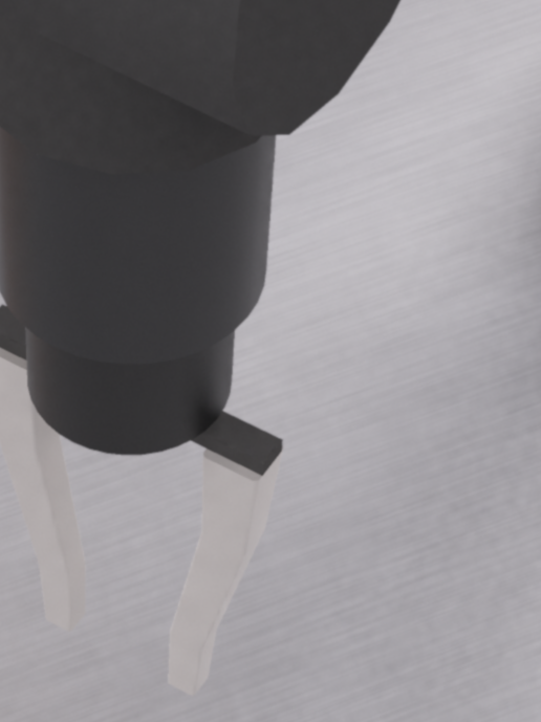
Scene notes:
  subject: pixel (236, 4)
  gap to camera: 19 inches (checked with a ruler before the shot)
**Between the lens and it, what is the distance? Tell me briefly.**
Pixel (236, 4) is at a depth of 19 inches.

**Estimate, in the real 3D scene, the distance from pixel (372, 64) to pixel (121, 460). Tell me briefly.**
The distance from pixel (372, 64) to pixel (121, 460) is 10 inches.

